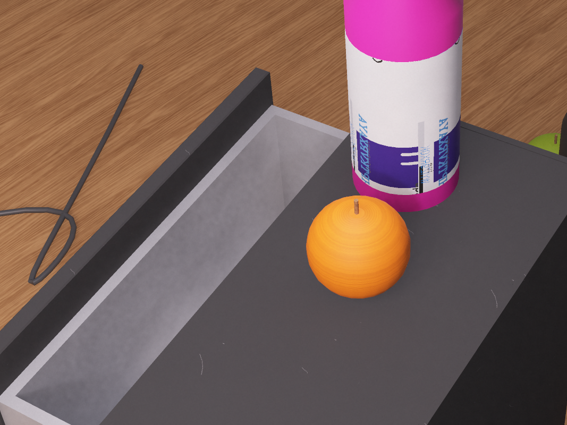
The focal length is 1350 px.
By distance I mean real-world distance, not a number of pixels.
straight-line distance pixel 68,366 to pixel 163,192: 13cm
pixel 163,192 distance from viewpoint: 88.8cm
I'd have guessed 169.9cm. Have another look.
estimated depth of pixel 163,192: 88.8cm
